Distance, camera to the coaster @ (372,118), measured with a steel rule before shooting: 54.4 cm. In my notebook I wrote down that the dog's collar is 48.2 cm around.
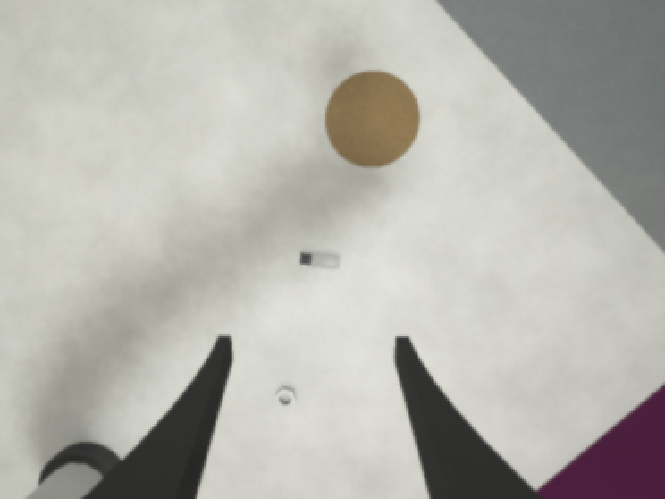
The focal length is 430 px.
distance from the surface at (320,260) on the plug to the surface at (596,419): 42.4 cm
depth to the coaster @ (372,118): 54.4 cm
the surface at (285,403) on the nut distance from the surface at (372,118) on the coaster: 39 cm
